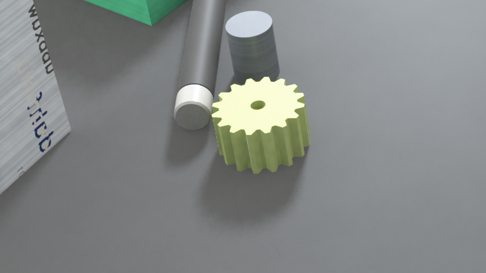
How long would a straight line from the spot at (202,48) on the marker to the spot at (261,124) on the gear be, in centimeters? About 7.9 centimeters.
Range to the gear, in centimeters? About 53.4 centimeters.
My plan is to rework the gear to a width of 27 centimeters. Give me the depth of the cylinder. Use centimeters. About 58.2 centimeters.
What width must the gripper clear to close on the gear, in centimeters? About 4.2 centimeters.
